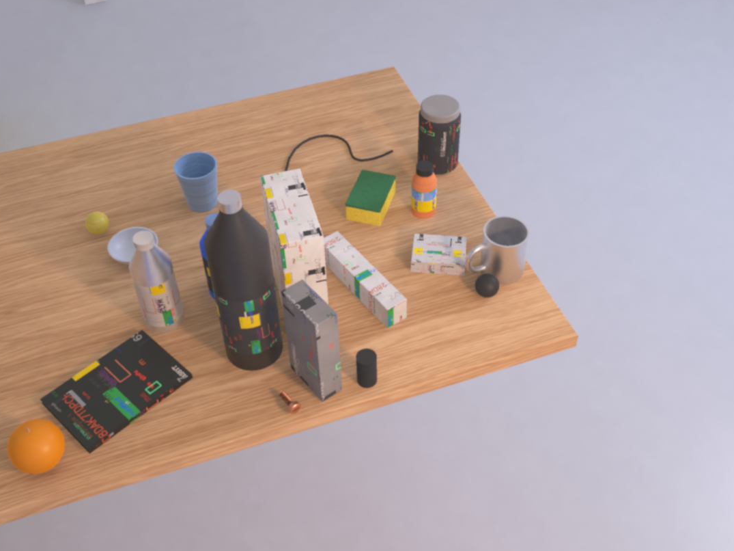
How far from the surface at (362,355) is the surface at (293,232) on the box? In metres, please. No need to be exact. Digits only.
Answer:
0.2
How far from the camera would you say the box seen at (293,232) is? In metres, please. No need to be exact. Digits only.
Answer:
1.3
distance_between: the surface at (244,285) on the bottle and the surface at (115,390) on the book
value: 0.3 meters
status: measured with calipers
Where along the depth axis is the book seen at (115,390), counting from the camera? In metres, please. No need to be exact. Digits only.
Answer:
1.5
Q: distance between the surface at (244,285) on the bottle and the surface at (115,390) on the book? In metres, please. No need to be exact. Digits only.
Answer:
0.3
